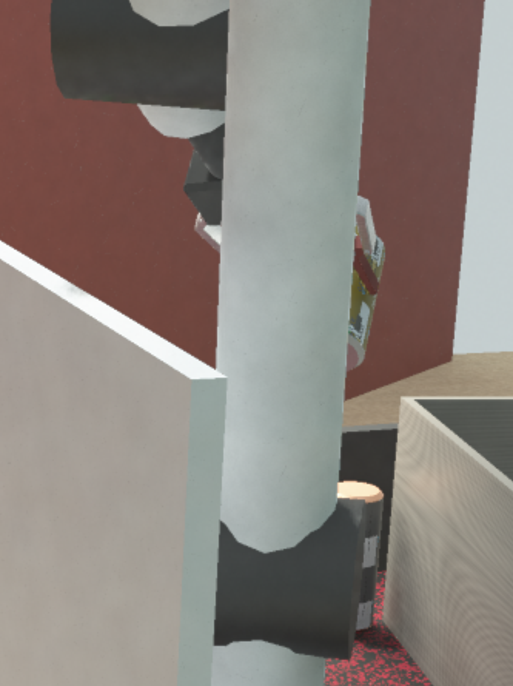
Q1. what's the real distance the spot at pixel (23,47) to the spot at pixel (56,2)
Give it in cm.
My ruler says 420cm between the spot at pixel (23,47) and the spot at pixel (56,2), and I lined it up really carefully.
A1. 420cm

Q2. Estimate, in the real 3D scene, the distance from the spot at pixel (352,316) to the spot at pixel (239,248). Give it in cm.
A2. 46.2cm

